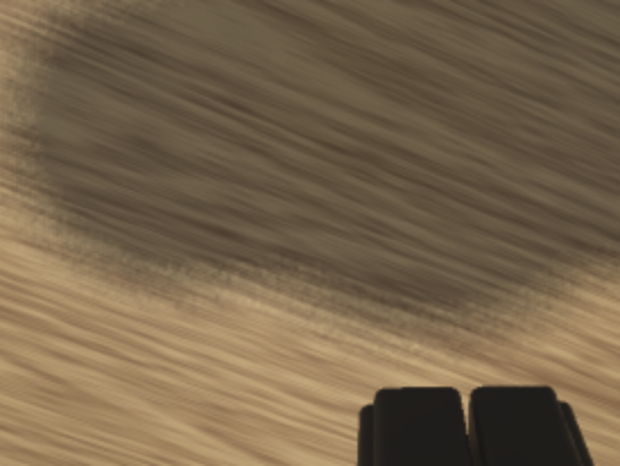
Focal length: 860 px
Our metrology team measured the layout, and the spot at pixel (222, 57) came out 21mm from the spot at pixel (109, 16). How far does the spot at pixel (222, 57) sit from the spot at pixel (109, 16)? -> Using the given value, 21mm.
